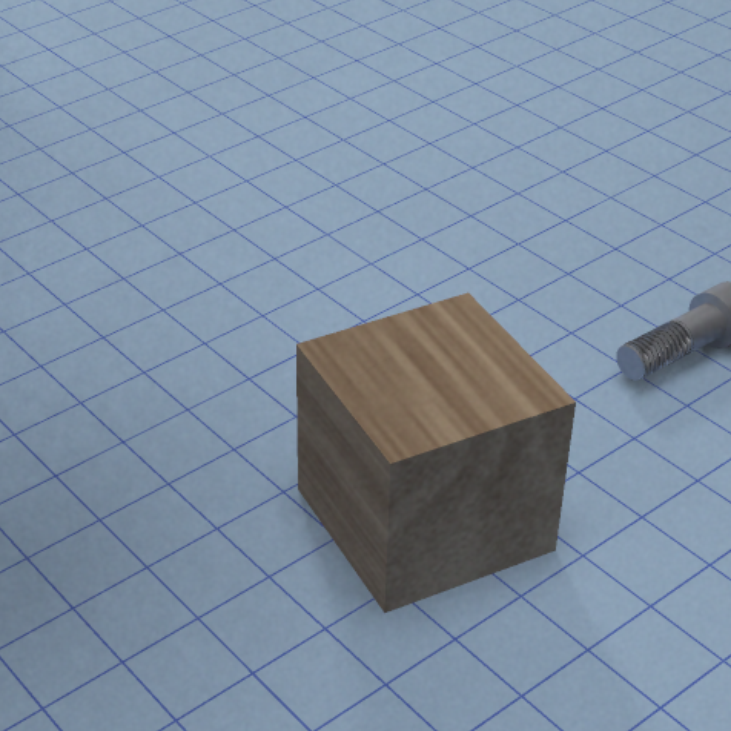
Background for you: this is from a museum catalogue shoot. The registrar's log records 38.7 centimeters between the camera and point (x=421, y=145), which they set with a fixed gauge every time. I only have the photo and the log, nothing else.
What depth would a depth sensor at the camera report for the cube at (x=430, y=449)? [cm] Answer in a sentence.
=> The camera sees the cube at (x=430, y=449) at a depth of 24.3 centimeters.
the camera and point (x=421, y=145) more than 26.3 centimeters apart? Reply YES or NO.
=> YES.
